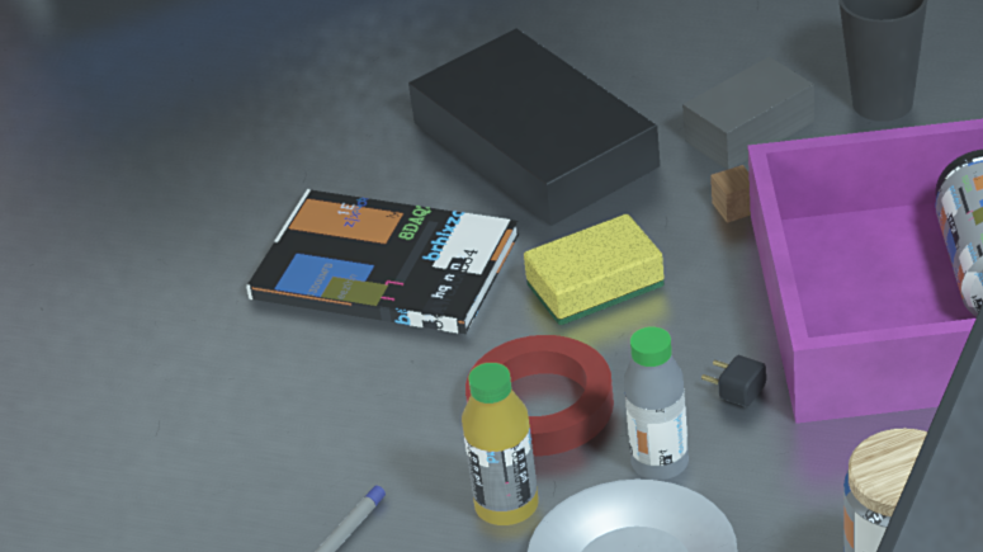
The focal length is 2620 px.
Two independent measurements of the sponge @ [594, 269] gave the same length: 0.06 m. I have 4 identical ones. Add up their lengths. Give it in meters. 0.24 m.
